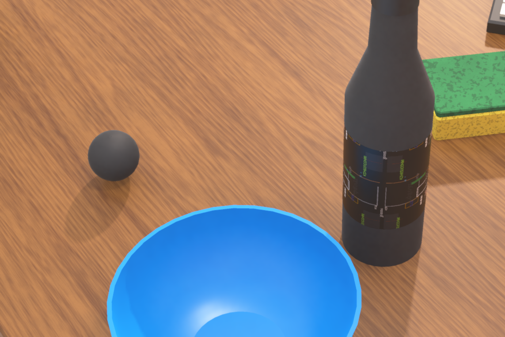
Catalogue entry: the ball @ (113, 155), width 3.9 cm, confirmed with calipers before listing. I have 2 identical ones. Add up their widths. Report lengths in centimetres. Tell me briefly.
That would be 7.8 cm.
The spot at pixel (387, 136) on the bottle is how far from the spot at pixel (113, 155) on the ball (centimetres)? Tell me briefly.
Straight line: 23.7 cm.
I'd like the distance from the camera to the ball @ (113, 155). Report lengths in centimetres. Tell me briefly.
87.7 cm from the camera.
